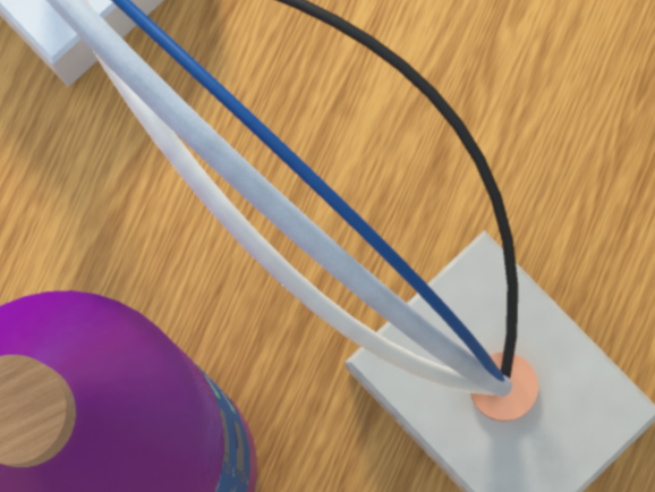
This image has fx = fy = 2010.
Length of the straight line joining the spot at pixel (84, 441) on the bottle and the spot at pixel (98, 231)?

Approximately 30.6 cm.

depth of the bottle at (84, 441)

Approximately 57.8 cm.

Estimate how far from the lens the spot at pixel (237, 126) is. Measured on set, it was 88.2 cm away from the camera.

88.2 cm.

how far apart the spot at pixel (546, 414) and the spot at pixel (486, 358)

Approximately 8.3 cm.

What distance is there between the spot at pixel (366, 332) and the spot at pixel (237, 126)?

Approximately 18.7 cm.

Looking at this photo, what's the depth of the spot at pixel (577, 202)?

Approximately 87 cm.

